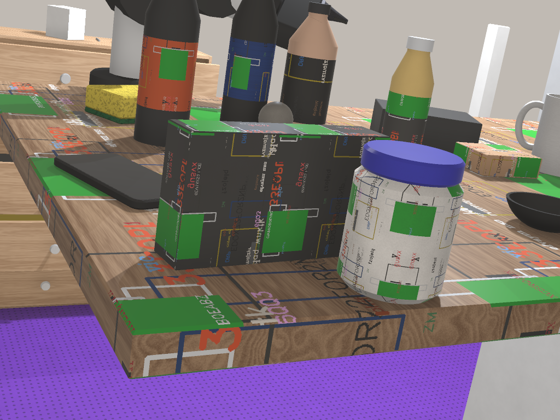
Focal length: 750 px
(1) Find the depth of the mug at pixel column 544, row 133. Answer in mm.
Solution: Close to 1013 mm.
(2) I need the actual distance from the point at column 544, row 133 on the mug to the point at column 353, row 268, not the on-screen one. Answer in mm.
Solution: Estimated: 618 mm.
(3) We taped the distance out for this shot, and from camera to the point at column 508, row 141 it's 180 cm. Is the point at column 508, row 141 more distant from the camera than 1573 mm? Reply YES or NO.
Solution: YES
